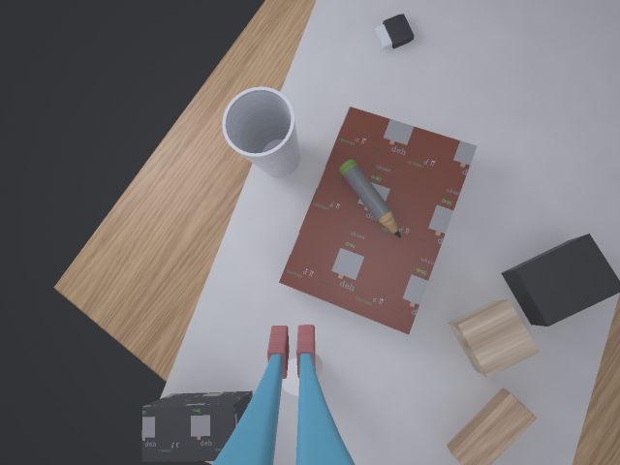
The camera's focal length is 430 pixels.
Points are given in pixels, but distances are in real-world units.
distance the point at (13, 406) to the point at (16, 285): 330 mm
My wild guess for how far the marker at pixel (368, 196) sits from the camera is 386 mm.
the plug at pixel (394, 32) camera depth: 475 mm
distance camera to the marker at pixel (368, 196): 410 mm
